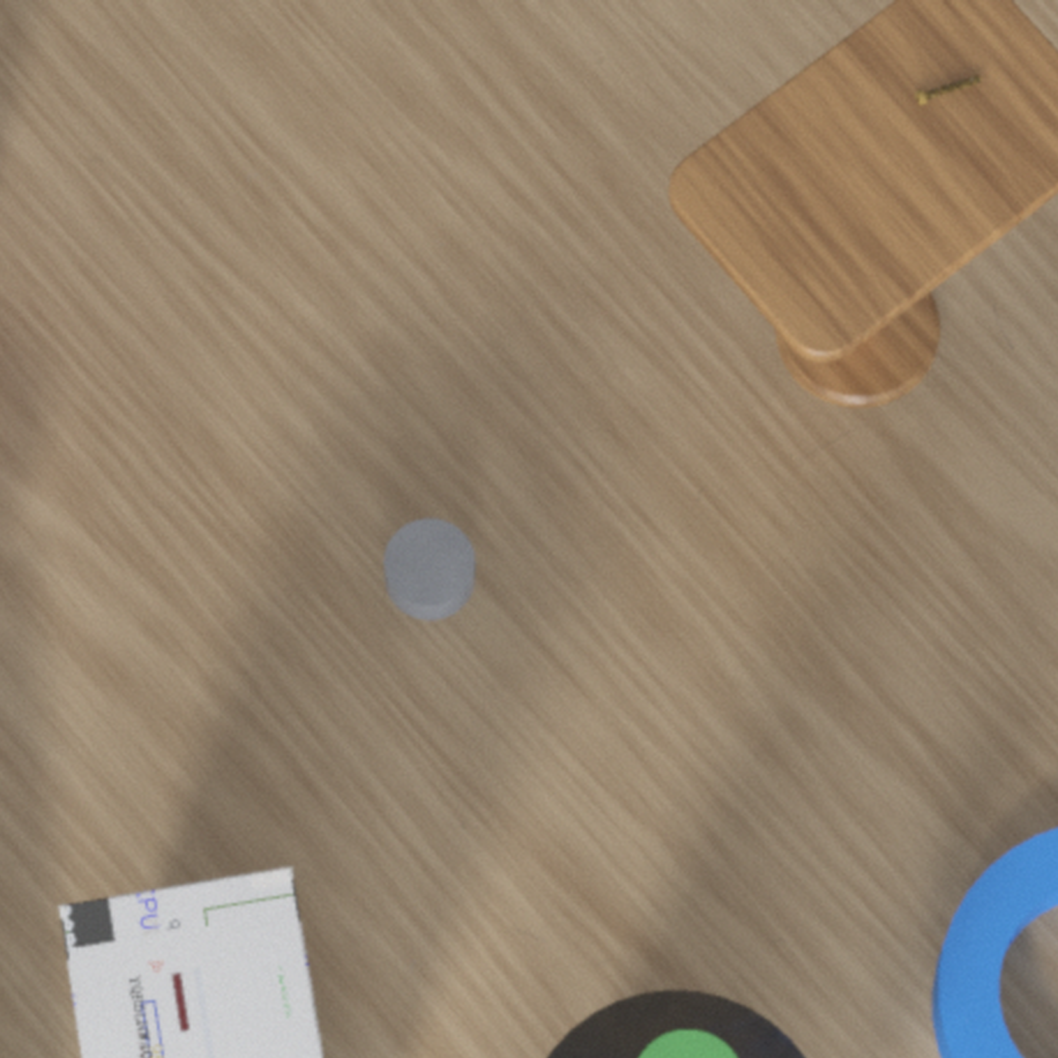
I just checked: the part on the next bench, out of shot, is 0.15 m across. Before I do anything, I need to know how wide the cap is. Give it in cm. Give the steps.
Distance ≈ 167.9 cm
Opposite edges: (384, 569), (474, 569)
Size in the image = 474 - 384 = 90 px
Focal length ≈ 5000 px
Physical size = distance · size in the image / focal length = 167.9 · 90 / 5000 = 3.0 cm
